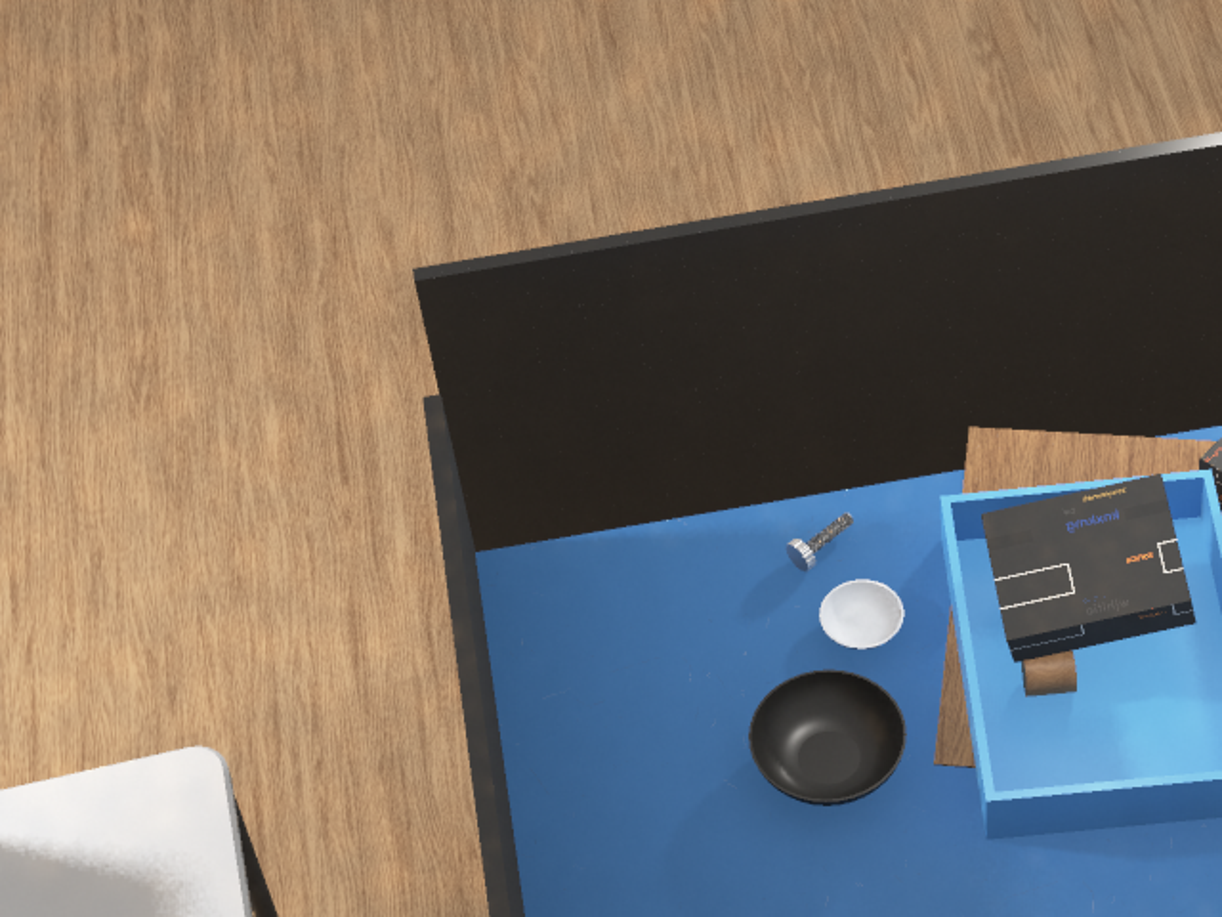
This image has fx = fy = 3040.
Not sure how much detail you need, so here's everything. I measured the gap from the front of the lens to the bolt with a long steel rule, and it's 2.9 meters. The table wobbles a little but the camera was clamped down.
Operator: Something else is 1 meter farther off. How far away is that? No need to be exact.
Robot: 3.9 meters
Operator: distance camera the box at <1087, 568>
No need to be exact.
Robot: Approximately 2.7 meters
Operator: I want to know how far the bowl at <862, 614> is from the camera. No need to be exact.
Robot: Approximately 2.9 meters
